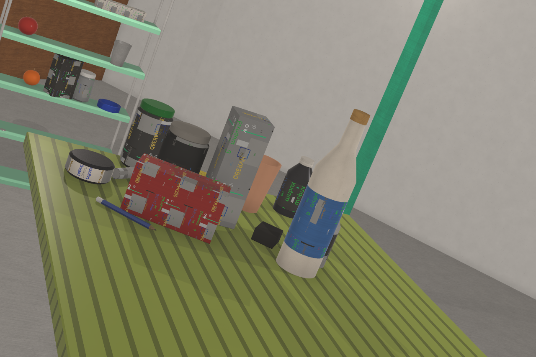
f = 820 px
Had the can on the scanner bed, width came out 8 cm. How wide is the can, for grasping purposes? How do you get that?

True size ≈ 8.0 cm (your figure)
No estimate is needed, so the answer is 8.0 cm.
